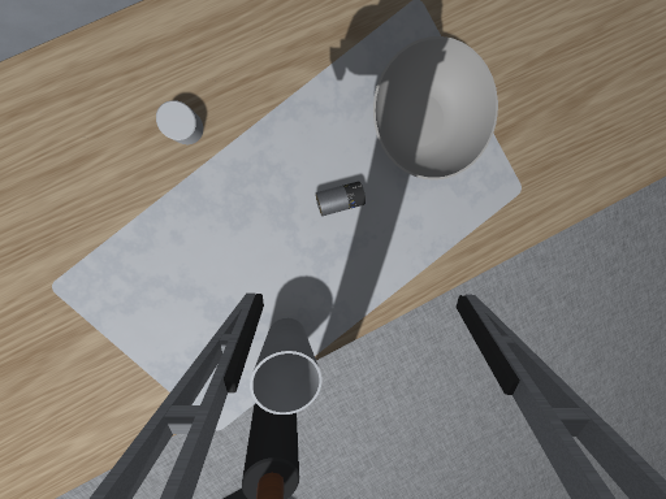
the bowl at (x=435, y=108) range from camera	396 mm
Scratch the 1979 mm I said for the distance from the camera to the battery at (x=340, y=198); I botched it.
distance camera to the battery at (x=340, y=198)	370 mm
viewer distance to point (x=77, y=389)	395 mm
